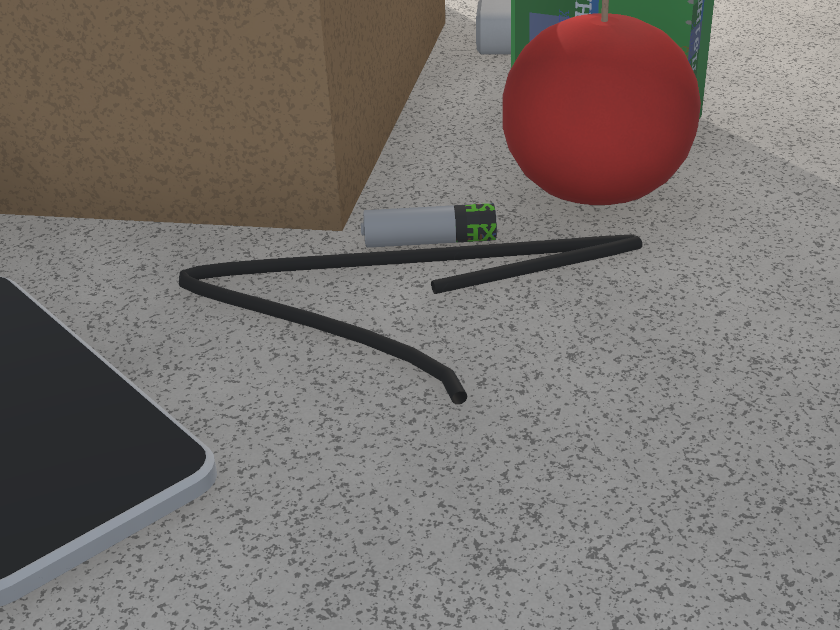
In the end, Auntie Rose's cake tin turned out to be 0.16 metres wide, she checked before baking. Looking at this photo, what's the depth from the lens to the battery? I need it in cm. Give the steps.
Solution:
True size: about 1.4 cm
Edge pixels: (427, 207), (429, 243)
Size in the image = sqrt((429 - 427)^2 + (243 - 207)^2) = 36 px
Focal length: about 1040 px
Depth = focal length * true size / size in the image = 1040 * 1.4 / 36 = 40.4 cm
